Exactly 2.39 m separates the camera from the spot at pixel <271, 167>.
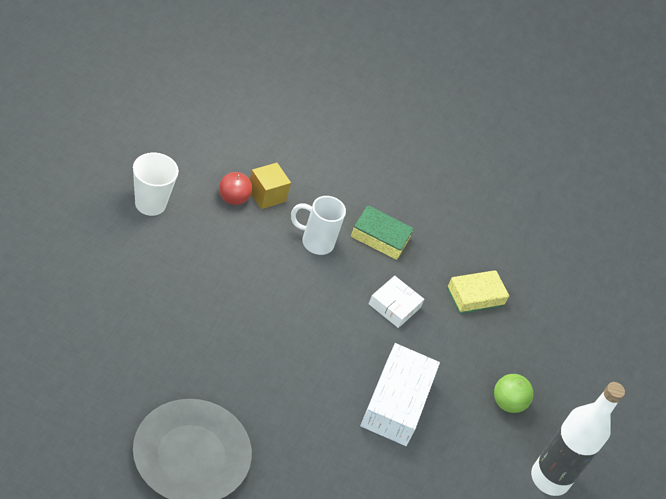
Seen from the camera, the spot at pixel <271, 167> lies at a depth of 2.39 m.
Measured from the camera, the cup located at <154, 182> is 2.34 m away.
